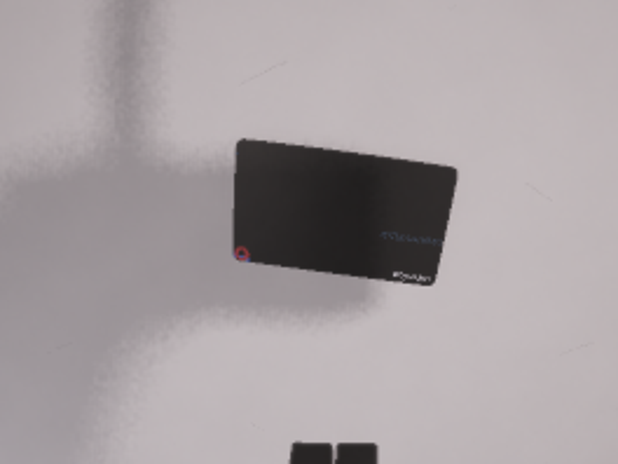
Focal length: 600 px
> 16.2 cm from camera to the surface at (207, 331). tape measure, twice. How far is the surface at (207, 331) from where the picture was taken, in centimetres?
16.2 cm
